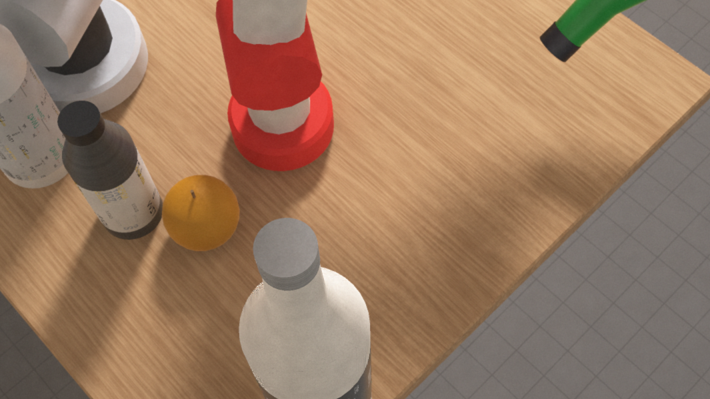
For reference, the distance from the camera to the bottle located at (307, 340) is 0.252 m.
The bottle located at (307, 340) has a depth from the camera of 0.252 m.
